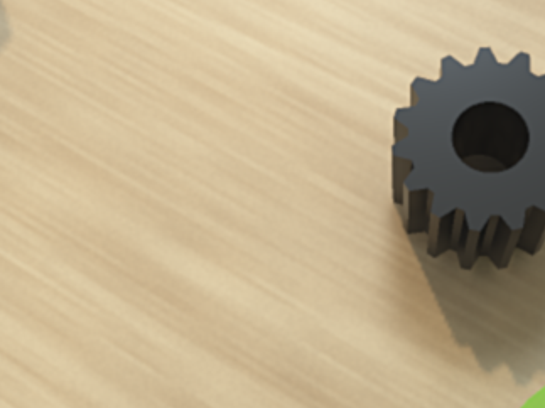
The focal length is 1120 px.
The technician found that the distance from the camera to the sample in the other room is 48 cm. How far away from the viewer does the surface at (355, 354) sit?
15.5 cm
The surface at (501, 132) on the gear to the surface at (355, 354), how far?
3.6 cm
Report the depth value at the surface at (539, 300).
15.5 cm
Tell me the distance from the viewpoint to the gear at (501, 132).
15.1 cm
